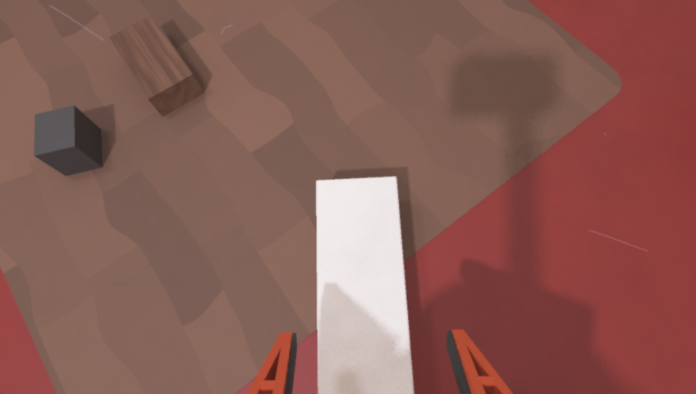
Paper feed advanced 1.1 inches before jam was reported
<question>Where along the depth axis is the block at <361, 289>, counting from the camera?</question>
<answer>Roughly 7.6 inches from the viewpoint.</answer>
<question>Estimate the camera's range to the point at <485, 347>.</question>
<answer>It's 8.2 inches away.</answer>
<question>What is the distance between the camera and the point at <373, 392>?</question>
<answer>Around 7 inches.</answer>
